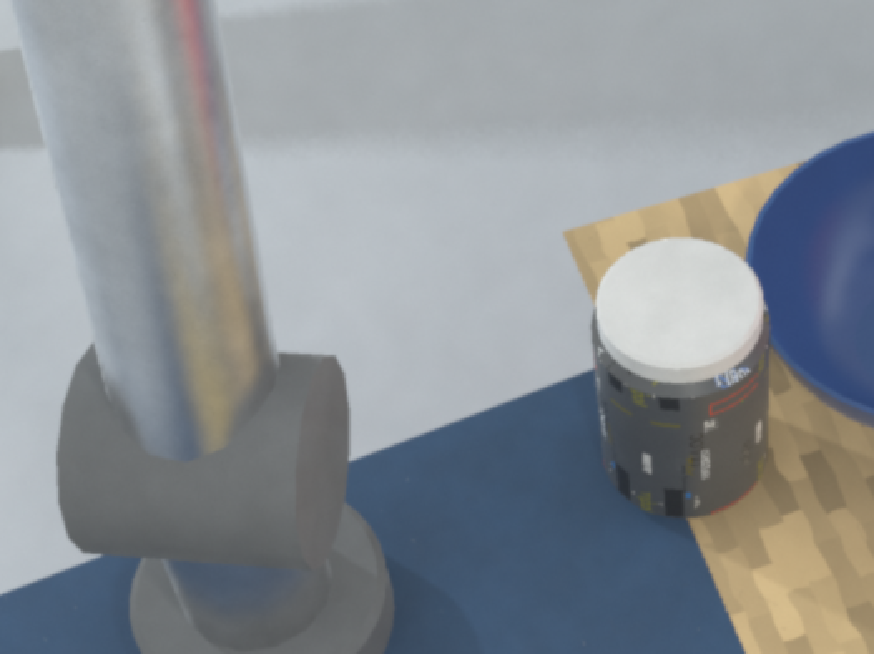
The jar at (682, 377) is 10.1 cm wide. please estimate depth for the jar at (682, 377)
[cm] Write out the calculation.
Actual size = 10.1 cm, as given
Endpoints: (595, 377), (768, 377)
Size in the image = 768 - 595 = 173 px
Focal length ≈ 2140 px
Depth = focal length · actual size / size in the image = 2140 · 10.1 / 173 = 124.9 cm
